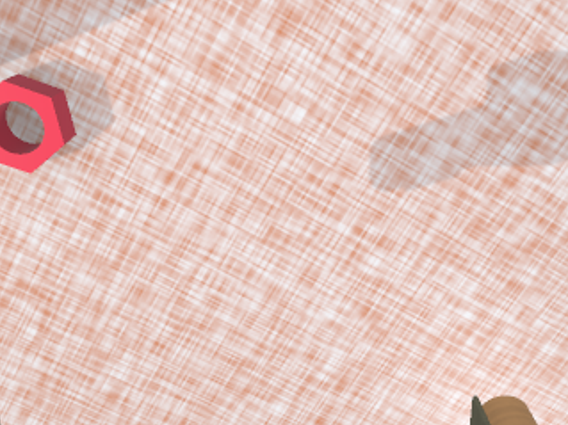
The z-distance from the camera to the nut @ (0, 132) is 21.6 cm.
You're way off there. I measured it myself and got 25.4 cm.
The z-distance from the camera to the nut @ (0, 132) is 25.4 cm.
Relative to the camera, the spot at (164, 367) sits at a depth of 29.9 cm.
